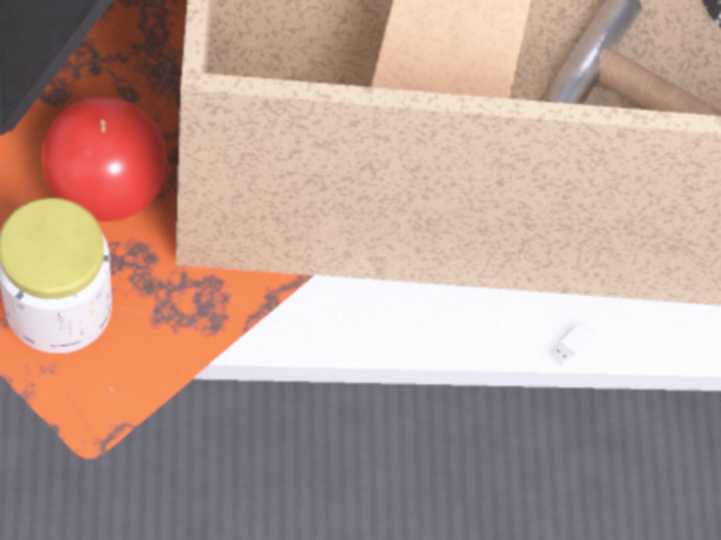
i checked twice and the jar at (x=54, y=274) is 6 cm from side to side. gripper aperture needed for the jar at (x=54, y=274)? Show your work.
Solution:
Real size = 6.0 cm, as given
No estimate is needed, so the answer is 6.0 cm.
